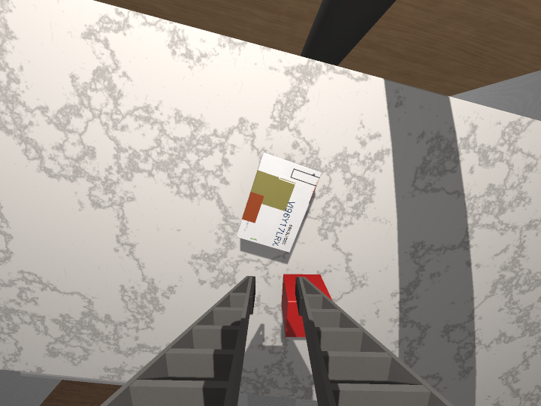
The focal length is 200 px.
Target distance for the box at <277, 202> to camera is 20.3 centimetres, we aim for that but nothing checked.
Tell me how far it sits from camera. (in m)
about 0.243 m
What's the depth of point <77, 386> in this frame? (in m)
about 1.483 m
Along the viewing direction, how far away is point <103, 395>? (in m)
about 1.468 m
